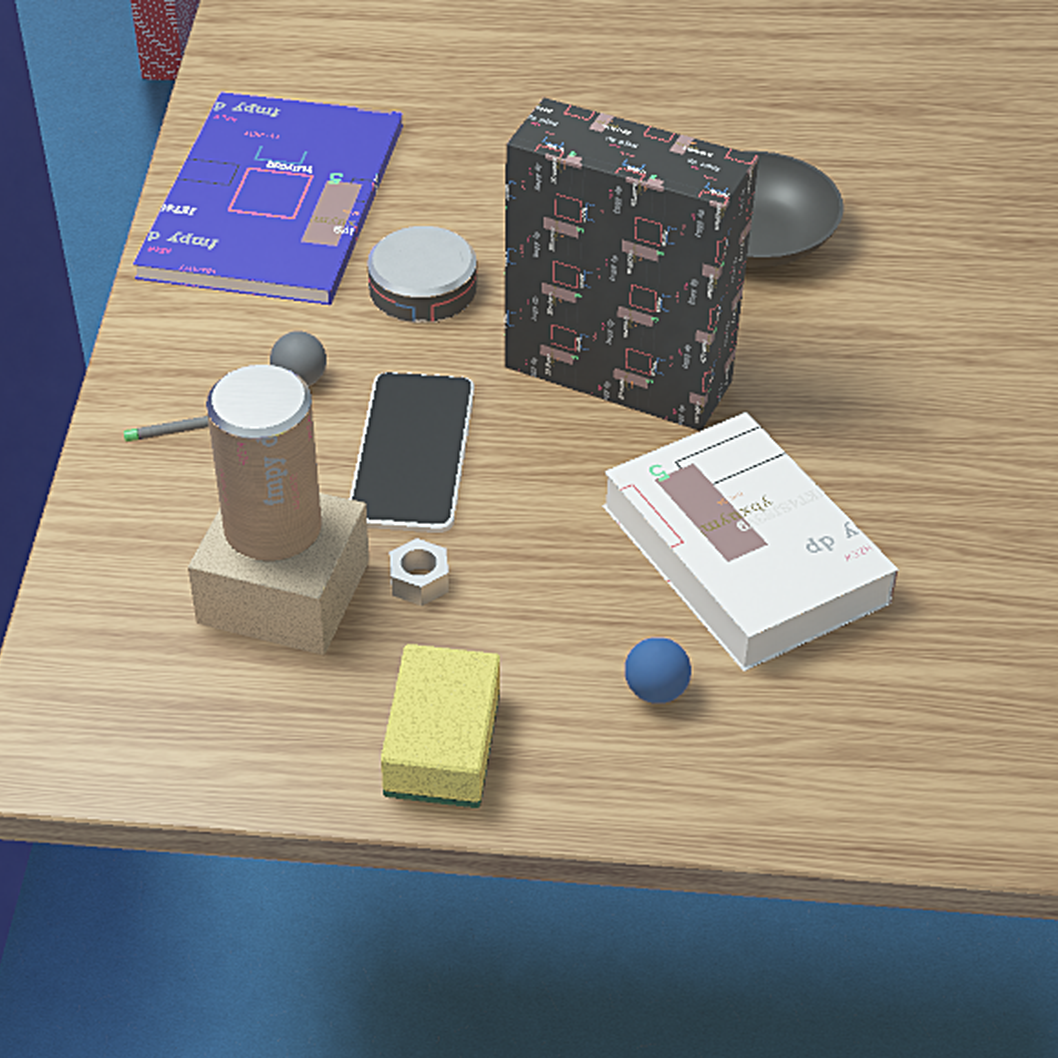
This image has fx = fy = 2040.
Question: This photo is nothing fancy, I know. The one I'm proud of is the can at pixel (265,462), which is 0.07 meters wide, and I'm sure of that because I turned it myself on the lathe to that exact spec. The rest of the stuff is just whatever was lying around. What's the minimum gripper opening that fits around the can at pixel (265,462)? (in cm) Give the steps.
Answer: Real size = 7.0 cm, as given
Answer: 7.0 cm
